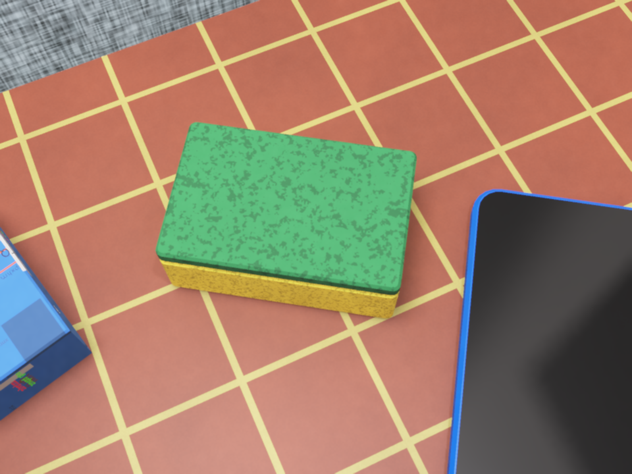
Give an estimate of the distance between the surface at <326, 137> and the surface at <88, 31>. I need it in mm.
313
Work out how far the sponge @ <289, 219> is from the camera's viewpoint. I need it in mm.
266
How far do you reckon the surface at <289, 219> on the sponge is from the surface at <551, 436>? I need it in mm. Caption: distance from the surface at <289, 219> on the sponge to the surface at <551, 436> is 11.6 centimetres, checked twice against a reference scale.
116
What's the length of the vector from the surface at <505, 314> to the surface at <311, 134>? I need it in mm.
109
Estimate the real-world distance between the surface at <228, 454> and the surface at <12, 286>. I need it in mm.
94
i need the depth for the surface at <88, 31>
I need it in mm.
553
